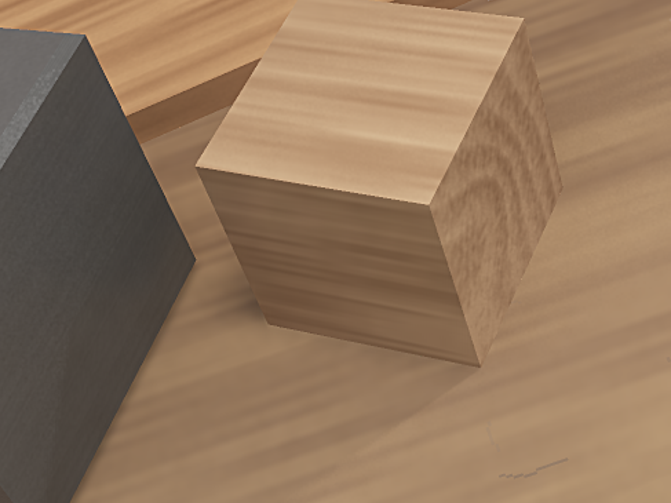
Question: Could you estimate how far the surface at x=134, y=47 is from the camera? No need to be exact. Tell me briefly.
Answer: About 28 centimetres from the camera.

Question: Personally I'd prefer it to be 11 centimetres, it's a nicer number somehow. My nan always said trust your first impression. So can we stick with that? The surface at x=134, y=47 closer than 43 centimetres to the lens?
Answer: Yes

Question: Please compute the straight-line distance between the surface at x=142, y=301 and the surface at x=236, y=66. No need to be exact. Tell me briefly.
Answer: Estimated: 5 centimetres.

